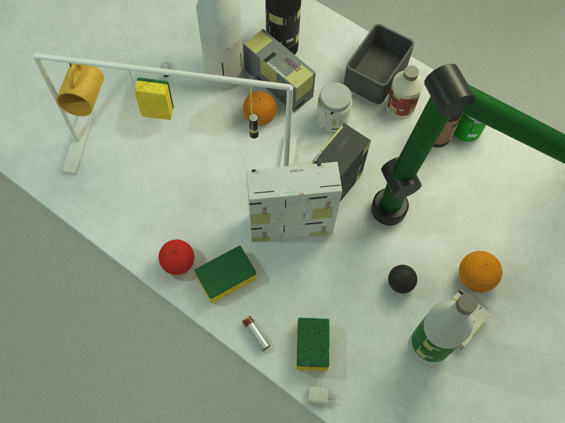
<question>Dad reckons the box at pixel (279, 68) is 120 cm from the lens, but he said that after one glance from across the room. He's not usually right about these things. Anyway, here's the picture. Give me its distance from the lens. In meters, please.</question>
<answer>around 1.51 m</answer>
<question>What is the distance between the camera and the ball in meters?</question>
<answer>around 1.36 m</answer>
